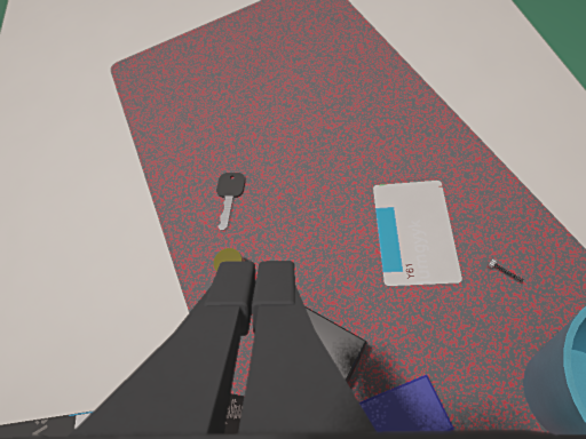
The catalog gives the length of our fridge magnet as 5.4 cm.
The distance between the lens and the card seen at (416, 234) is 29.1 cm.
